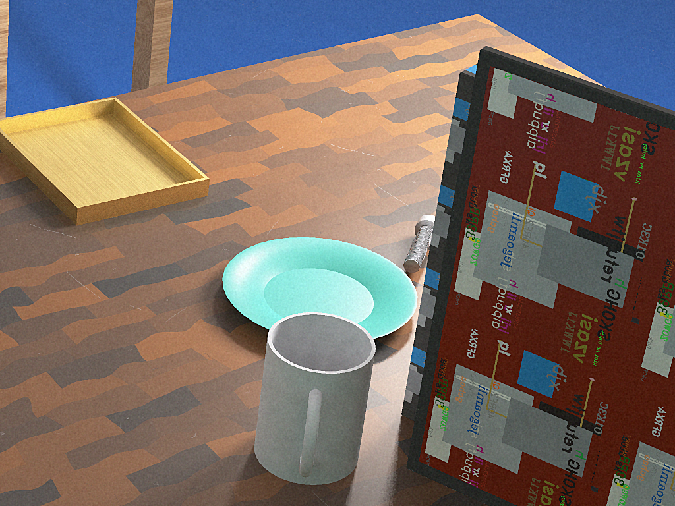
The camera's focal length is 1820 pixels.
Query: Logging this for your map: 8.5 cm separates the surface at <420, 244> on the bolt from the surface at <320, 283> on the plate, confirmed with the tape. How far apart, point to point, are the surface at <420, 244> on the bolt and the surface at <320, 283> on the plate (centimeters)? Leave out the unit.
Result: 8.5
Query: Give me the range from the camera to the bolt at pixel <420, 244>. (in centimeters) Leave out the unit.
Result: 128.9
